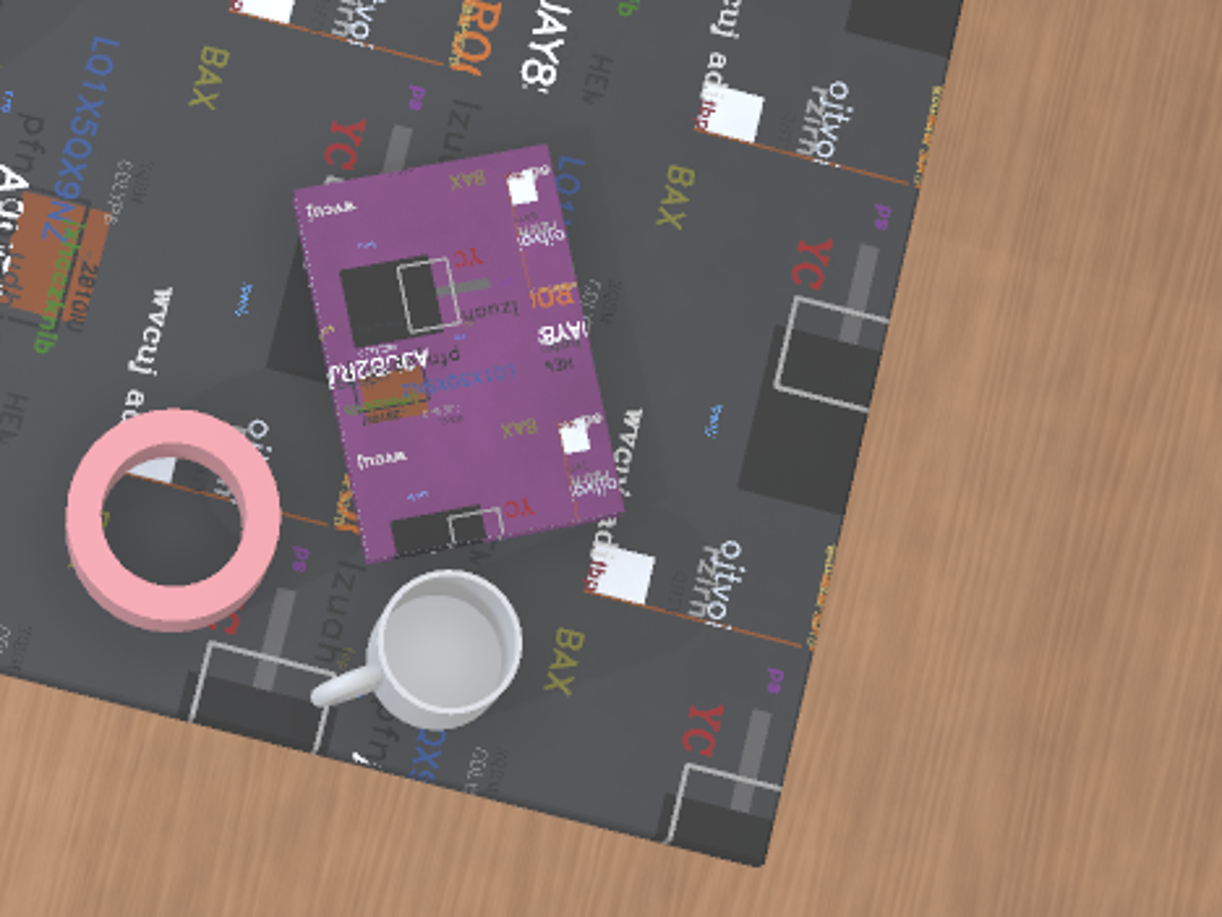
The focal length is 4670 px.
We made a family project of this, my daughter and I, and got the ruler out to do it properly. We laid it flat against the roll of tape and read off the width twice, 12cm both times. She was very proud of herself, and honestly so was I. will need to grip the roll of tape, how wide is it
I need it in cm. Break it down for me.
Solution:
Actual size ≈ 12.0 cm (your figure)
No estimate is needed, so the answer is 12.0 cm.
